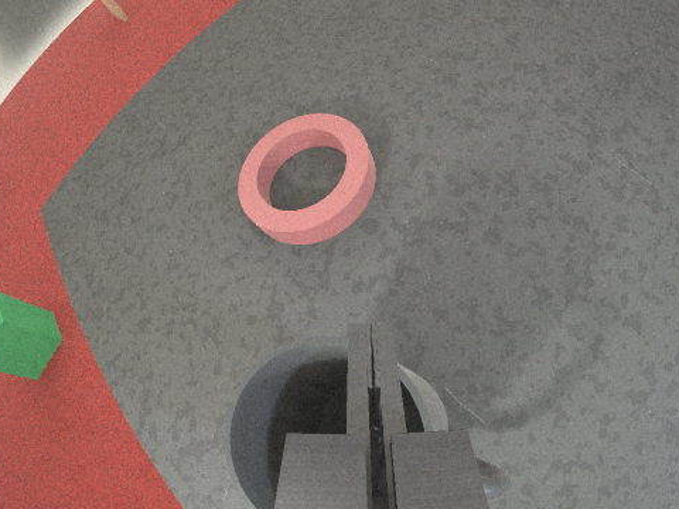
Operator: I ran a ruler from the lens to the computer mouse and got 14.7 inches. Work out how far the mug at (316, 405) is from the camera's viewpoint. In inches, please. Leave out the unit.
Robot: 9.4
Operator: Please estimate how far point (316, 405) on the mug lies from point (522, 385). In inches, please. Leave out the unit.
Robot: 5.1
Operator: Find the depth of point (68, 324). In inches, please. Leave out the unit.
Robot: 54
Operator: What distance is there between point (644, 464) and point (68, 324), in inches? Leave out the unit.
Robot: 69.9
